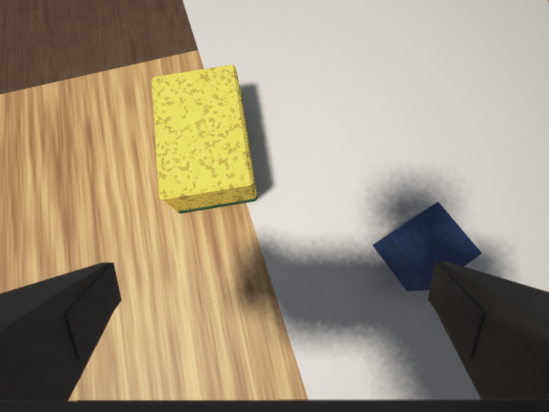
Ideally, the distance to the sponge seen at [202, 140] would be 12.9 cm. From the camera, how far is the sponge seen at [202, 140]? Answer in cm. About 21.3 cm.
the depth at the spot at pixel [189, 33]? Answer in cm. About 115.9 cm.
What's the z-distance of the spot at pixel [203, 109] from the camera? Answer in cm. About 21.9 cm.
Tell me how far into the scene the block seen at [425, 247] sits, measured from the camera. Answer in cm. About 18.9 cm.
